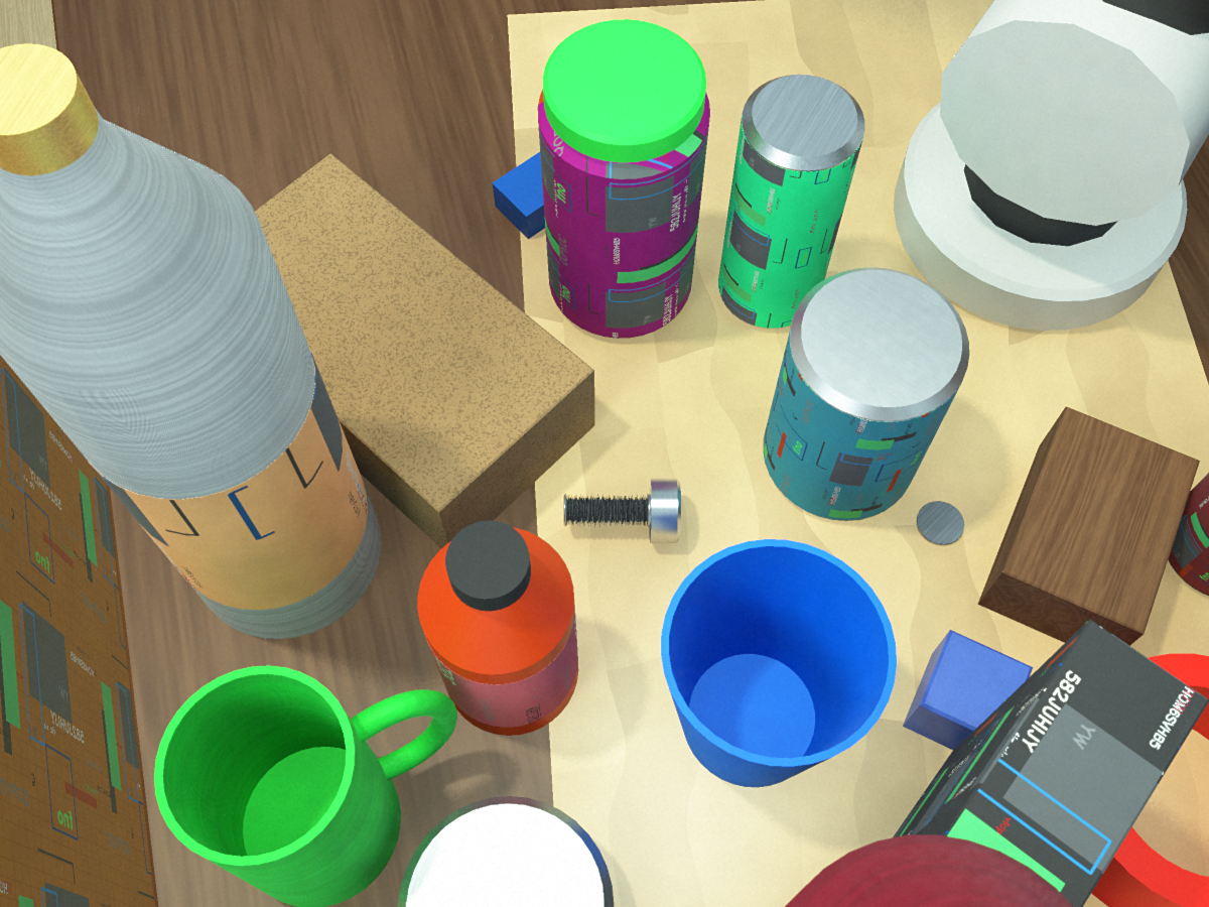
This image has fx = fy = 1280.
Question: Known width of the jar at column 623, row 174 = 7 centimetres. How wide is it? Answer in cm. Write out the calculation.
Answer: Real span ≈ 7.0 cm (from the question)
So the width is 7.0 cm.
